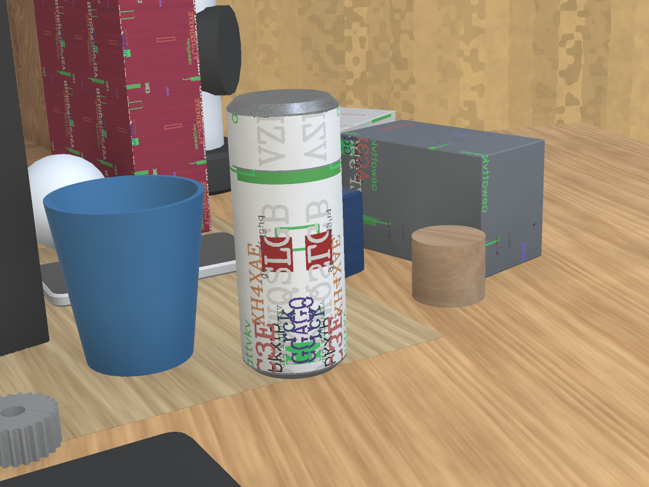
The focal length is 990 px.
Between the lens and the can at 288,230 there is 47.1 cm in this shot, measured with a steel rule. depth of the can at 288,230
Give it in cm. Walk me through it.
Distance = 47.1 cm (as stated)
Answer: 47.1 cm
